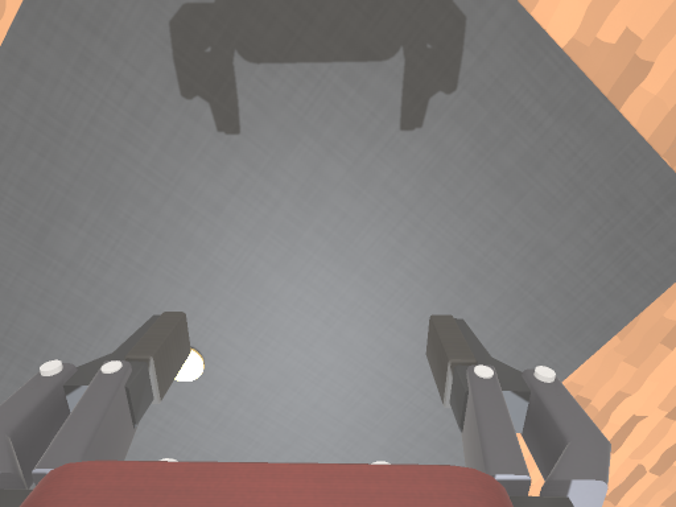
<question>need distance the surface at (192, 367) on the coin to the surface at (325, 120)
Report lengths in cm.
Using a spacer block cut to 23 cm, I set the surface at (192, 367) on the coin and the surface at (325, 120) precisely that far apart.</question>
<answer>23 cm</answer>
